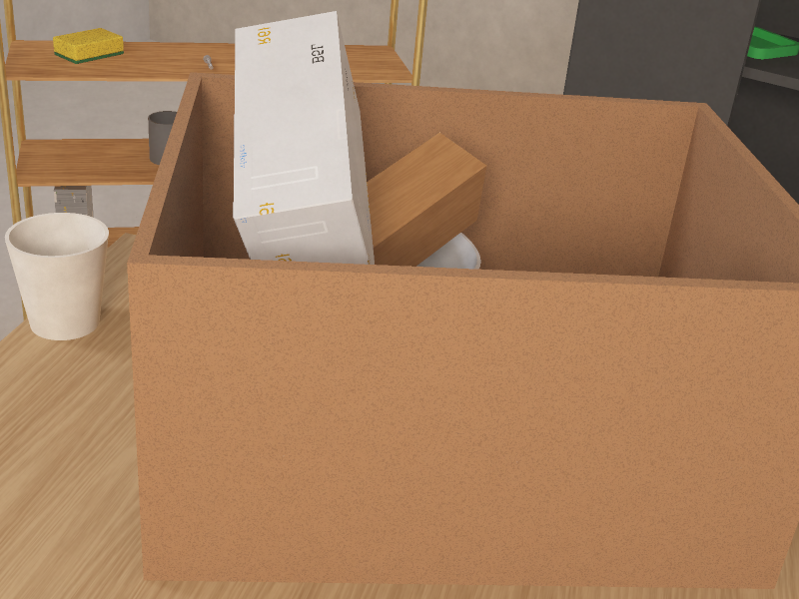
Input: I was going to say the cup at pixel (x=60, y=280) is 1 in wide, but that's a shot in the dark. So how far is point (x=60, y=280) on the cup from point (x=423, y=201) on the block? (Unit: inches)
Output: Approximately 12.1 in.
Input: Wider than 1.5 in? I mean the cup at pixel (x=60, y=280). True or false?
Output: True.
